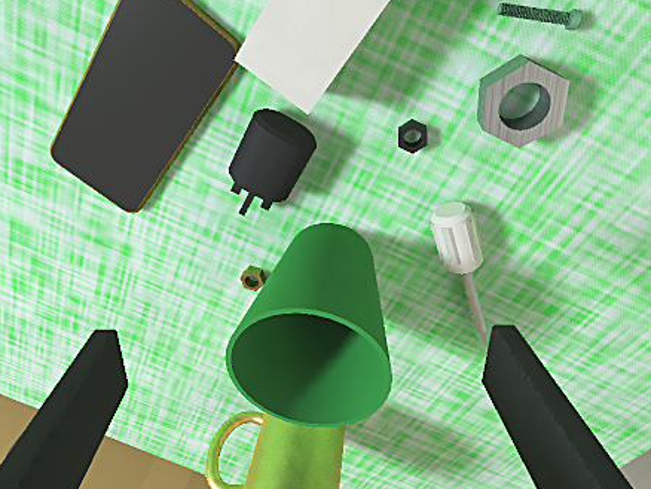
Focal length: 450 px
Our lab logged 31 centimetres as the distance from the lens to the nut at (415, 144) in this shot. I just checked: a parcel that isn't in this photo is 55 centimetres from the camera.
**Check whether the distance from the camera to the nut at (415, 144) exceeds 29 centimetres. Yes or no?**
yes

